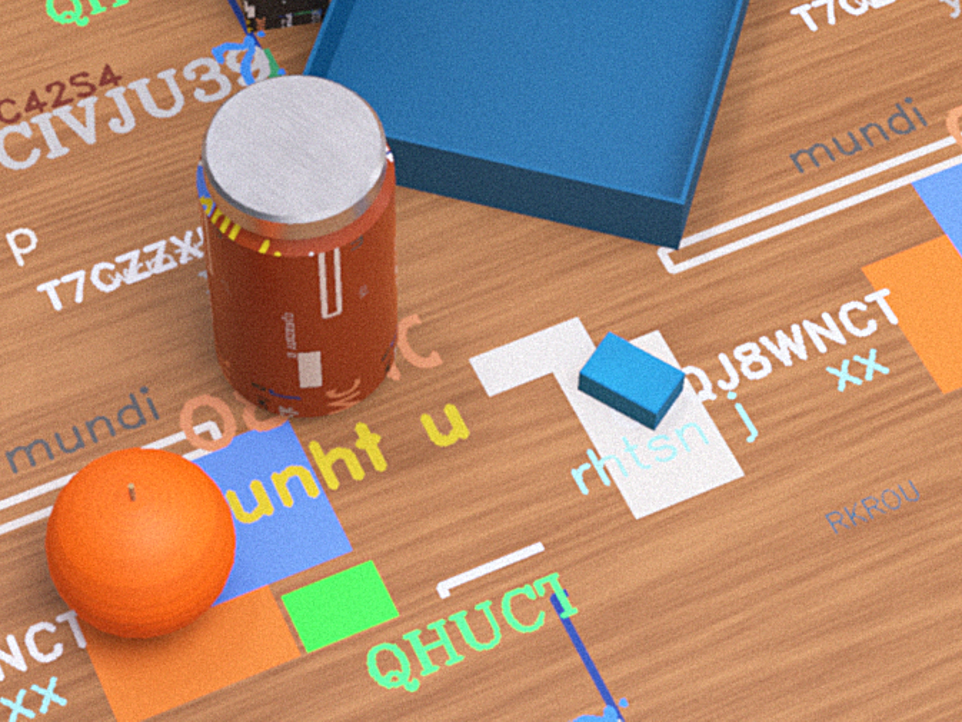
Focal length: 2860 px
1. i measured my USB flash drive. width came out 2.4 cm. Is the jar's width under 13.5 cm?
yes
